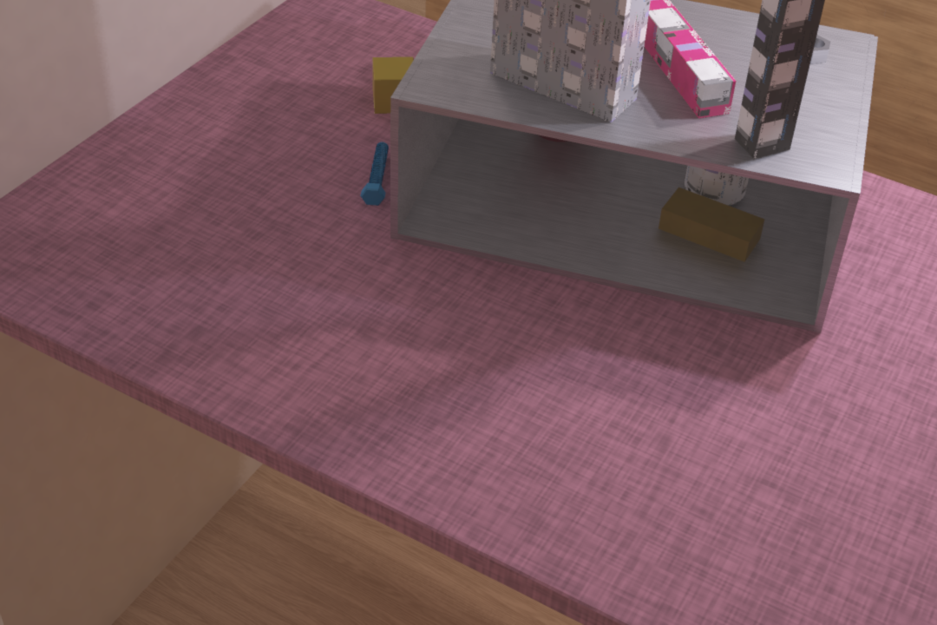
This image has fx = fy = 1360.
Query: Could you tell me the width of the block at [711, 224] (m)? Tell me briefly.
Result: Roughly 0.05 metres.
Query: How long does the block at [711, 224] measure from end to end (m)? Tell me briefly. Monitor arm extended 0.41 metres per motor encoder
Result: Roughly 0.11 metres.
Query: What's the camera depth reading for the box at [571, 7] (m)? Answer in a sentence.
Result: It's roughly 1.37 metres from the lens.
